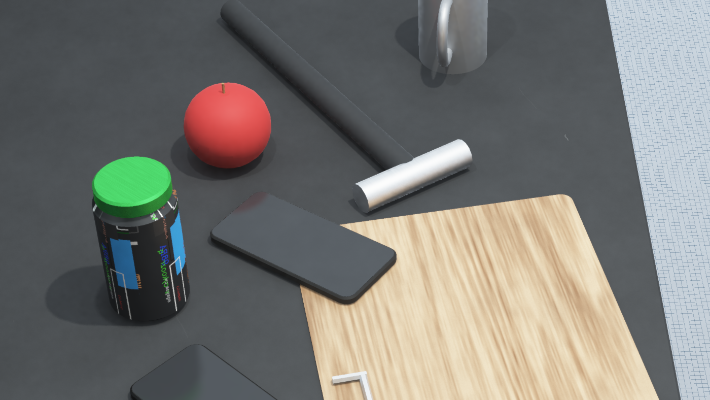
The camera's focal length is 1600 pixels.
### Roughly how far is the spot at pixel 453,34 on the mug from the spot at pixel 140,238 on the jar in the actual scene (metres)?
0.43

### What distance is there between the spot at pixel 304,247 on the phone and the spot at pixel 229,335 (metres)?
0.11

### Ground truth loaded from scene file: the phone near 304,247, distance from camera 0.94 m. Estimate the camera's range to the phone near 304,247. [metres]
0.94

